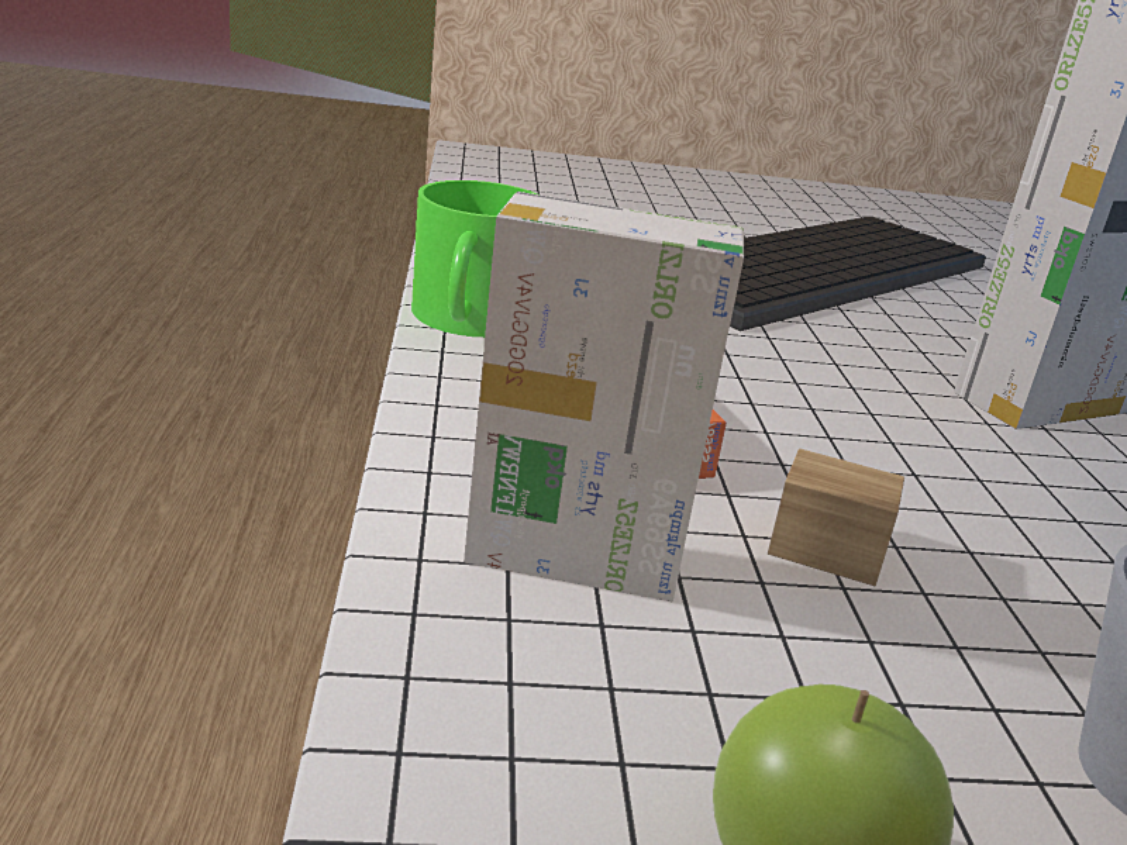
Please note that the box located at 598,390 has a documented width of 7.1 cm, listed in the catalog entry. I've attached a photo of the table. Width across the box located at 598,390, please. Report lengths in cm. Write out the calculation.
True size ~ 7.1 cm, as given
There's nothing to calculate: the width is 7.1 cm.
